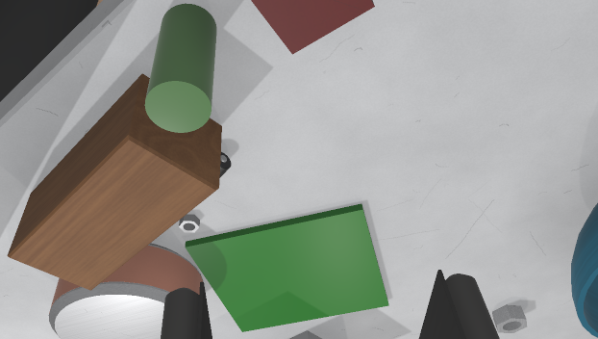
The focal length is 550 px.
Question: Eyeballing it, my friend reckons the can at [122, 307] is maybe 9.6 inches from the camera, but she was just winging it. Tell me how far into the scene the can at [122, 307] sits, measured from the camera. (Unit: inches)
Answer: 11.4

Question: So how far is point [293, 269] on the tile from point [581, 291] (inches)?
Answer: 5.9

